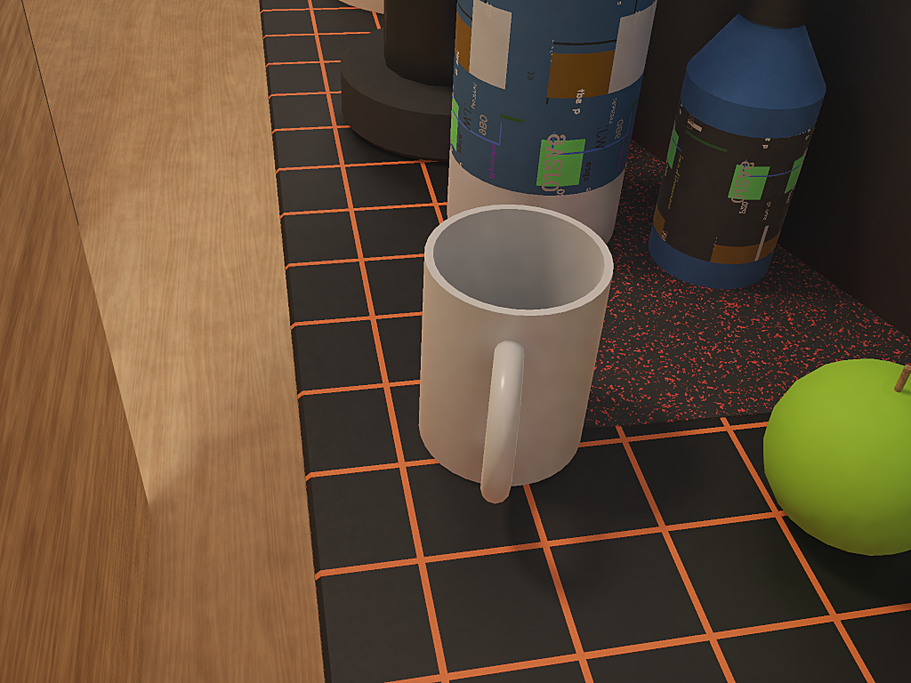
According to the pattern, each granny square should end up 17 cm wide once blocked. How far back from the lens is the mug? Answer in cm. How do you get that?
Physical span ≈ 6.2 cm
Opposite edges: (422, 336), (593, 370)
Span in the image = √((593 − 422)² + (370 − 336)²) = 174 px
Focal length ≈ 950 px
Distance from the camera = focal length × physical span ÷ span in the image = 950 × 6.2 ÷ 174 = 33.9 cm
